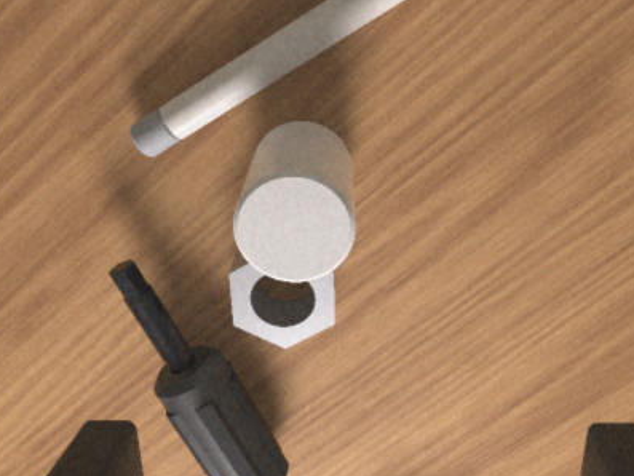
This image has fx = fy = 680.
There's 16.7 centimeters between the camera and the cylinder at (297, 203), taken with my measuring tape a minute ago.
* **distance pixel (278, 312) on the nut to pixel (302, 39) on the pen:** 8.9 centimeters
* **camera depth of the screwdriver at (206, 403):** 22.1 centimeters
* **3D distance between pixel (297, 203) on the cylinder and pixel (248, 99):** 5.1 centimeters
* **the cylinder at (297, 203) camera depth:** 16.7 centimeters
